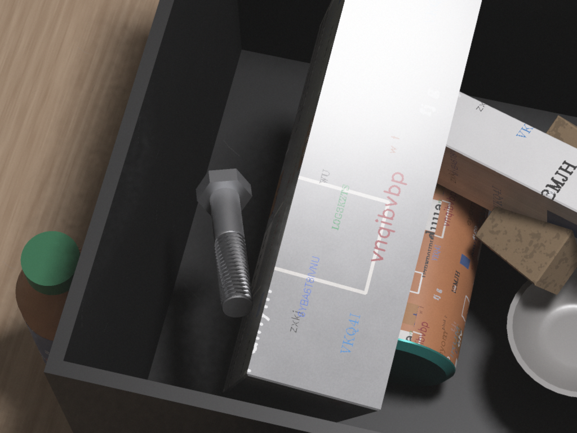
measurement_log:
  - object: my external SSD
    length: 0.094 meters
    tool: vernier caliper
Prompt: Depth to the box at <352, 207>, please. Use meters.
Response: 0.73 meters.

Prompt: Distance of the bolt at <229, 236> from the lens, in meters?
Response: 0.828 meters.

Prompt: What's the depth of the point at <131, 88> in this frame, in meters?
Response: 1.031 meters.

